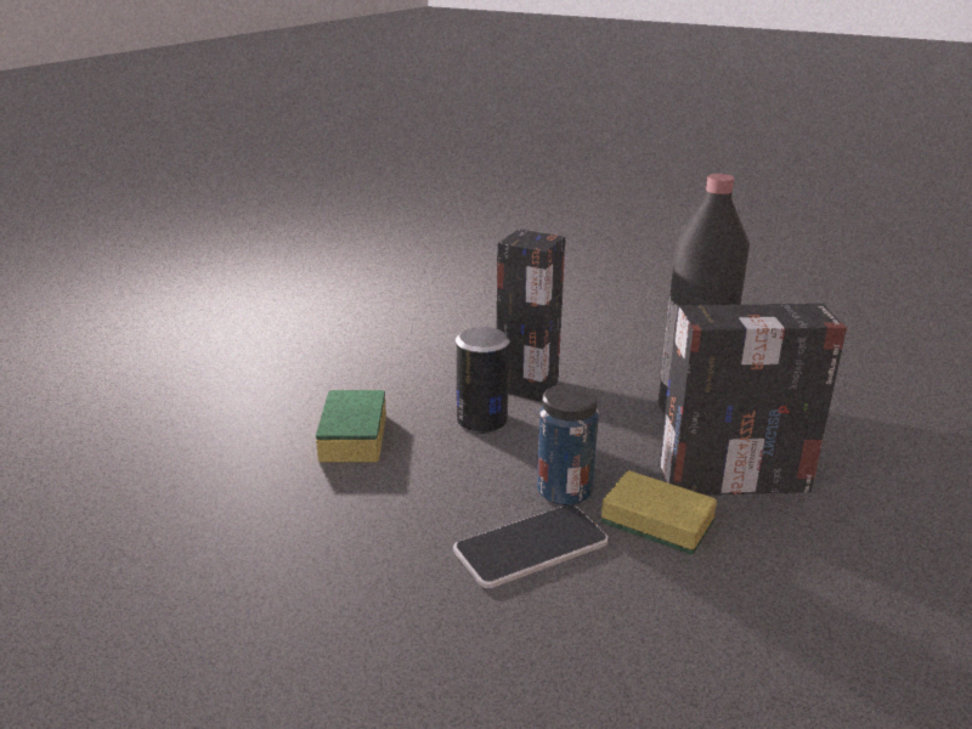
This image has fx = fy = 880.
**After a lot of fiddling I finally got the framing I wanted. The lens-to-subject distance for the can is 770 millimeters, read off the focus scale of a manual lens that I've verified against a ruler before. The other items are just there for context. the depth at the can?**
770 millimeters

